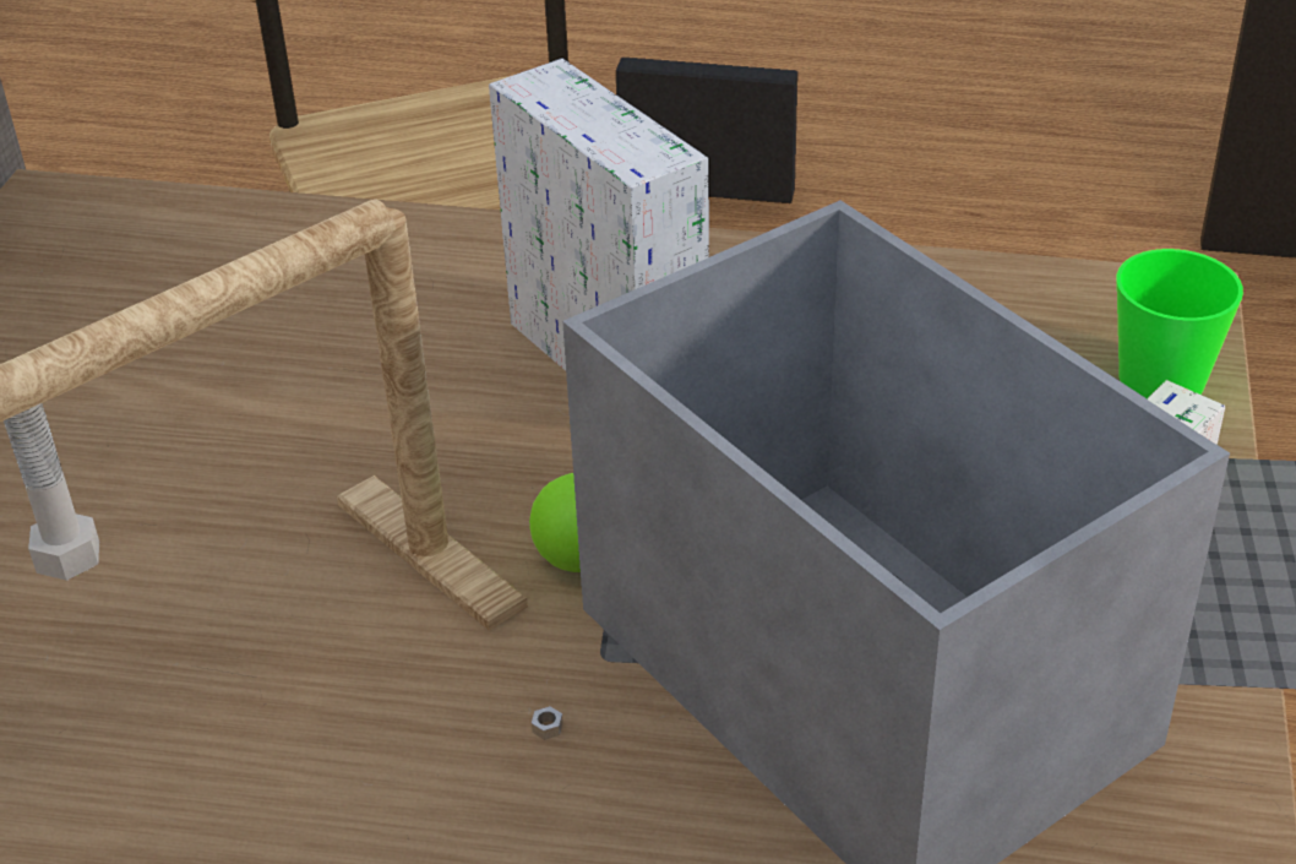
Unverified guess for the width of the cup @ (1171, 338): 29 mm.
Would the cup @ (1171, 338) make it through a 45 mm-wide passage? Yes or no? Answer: no
